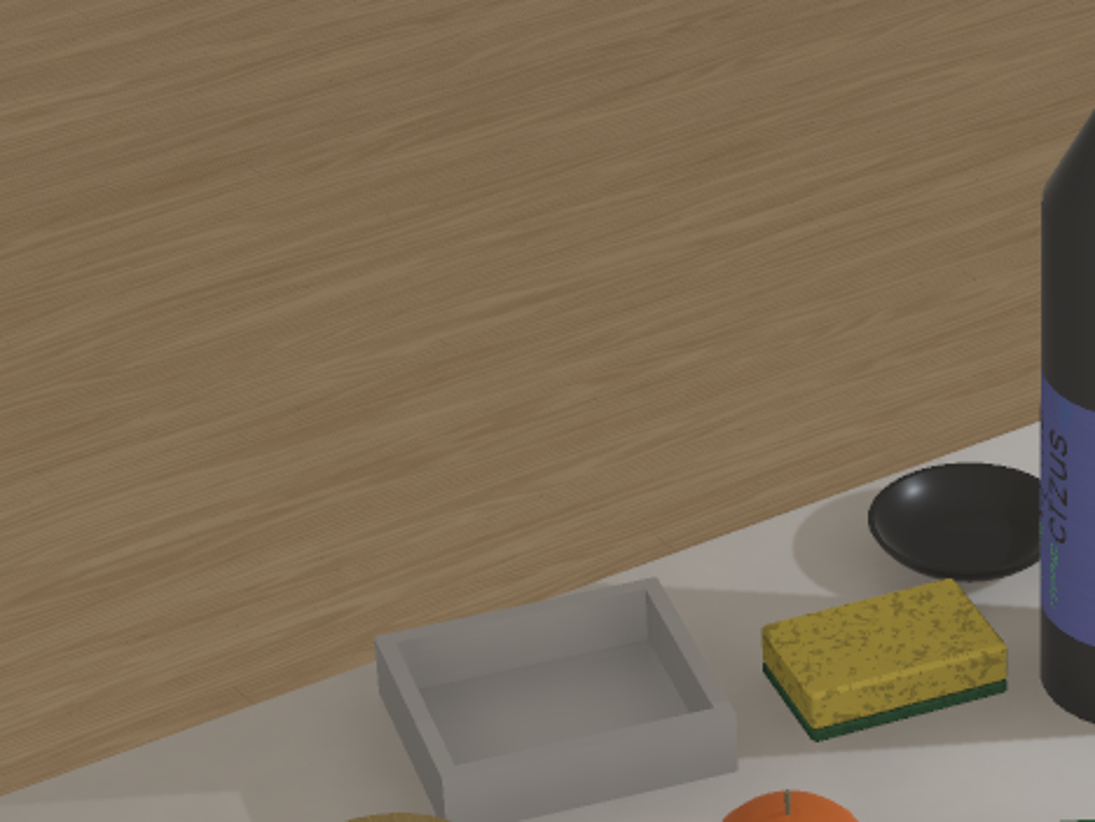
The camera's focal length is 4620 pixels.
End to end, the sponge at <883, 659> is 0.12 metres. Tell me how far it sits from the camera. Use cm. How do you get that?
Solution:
True size = 12.0 cm (from the question)
Opposite edges: (774, 687), (992, 632)
Size in pixels = sqrt((992 - 774)^2 + (687 - 632)^2) = 225 px
Distance from the camera = focal length * true size / size in pixels = 4620 * 12.0 / 225 = 246.4 cm
